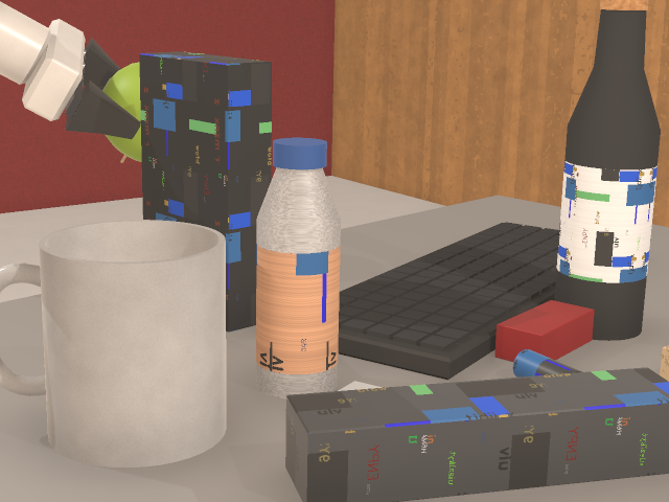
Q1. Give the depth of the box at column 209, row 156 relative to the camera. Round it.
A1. approx. 0.71 m

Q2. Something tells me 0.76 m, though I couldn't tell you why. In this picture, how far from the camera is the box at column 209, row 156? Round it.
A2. approx. 0.71 m

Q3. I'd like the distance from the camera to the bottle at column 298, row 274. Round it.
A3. approx. 0.6 m

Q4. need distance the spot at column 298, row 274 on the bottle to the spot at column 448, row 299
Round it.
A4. approx. 0.18 m

